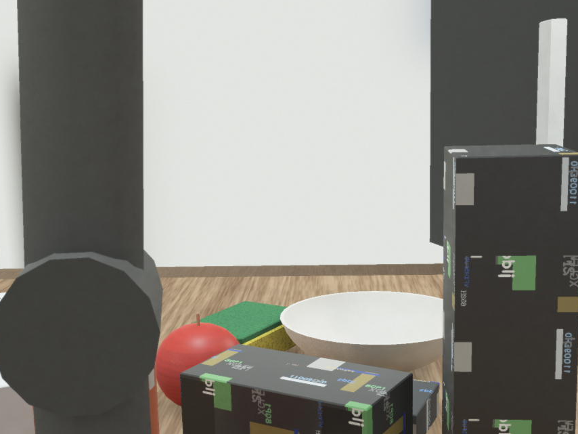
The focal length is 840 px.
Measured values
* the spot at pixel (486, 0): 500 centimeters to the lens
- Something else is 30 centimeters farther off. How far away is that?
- 530 centimeters
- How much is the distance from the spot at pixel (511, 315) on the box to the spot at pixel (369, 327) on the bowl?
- 35.4 centimeters
